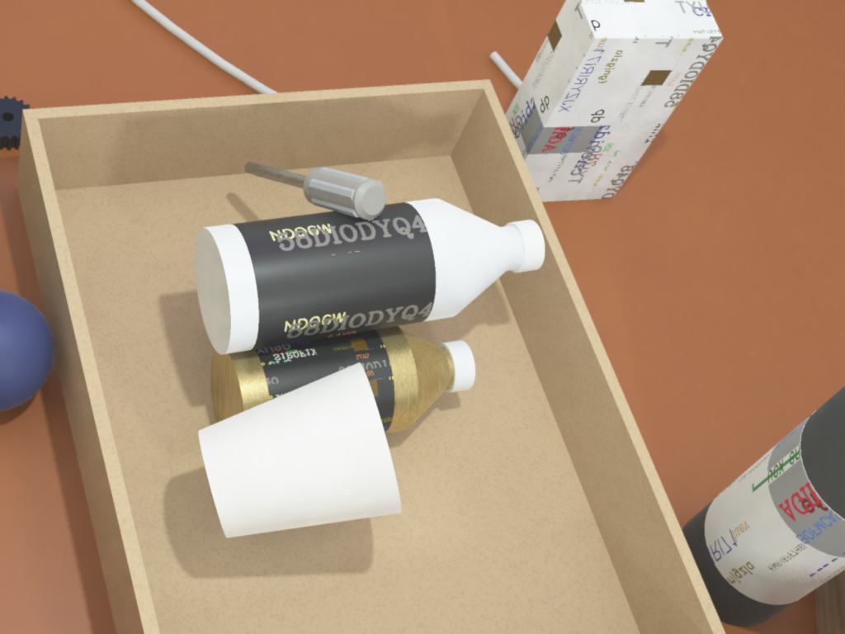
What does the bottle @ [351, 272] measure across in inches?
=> 2.5 in.
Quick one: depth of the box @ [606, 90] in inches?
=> 33.3 in.
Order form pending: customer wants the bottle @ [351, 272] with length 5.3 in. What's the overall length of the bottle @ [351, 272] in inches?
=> 8 in.
